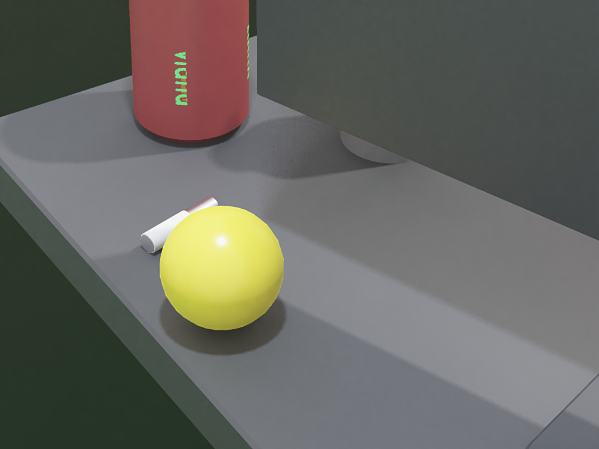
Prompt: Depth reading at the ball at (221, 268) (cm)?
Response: Looks like 91.9cm.

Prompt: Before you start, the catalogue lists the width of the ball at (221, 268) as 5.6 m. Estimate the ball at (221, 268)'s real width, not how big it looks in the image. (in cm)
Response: It looks closer to 5.6cm, so I'd double-check that 5.6 m.

